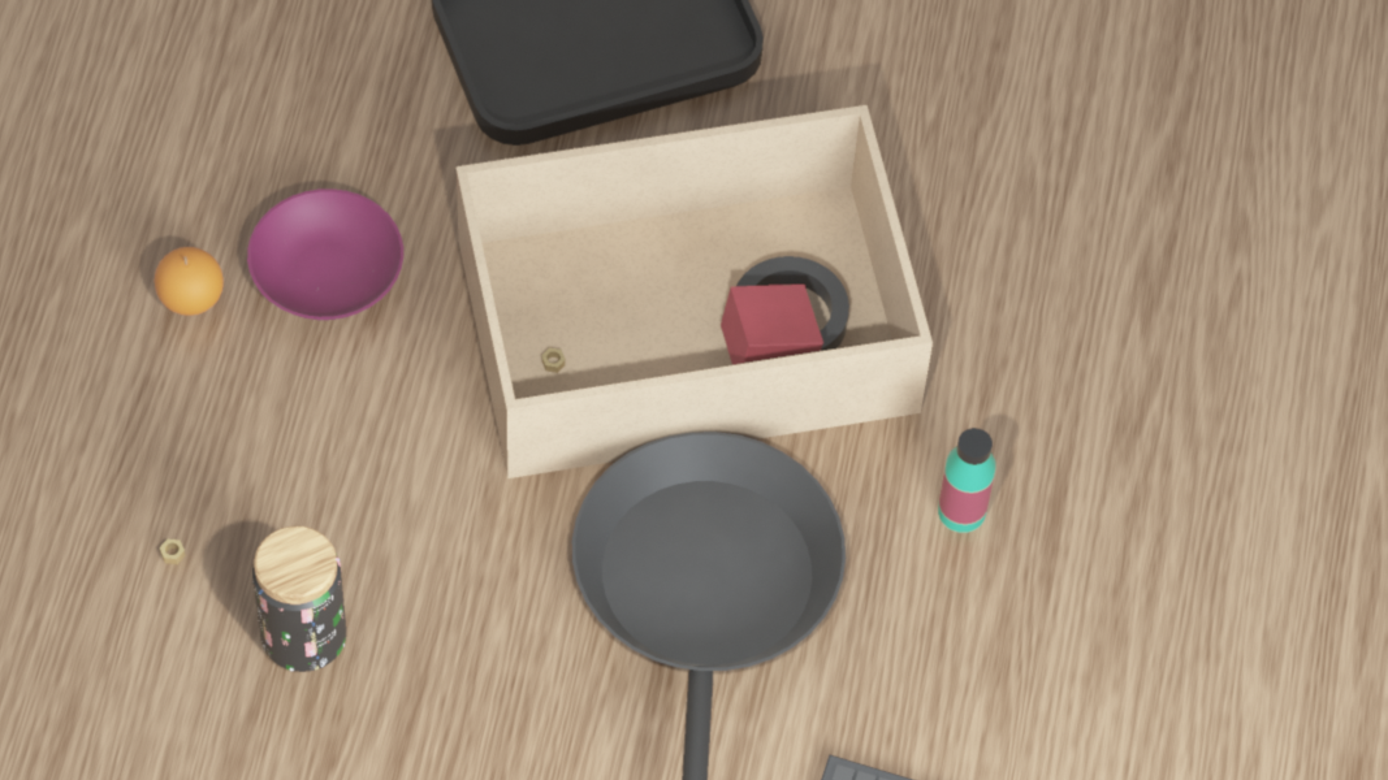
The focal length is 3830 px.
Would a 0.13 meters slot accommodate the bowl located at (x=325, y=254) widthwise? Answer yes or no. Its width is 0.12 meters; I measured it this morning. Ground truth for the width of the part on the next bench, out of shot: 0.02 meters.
yes
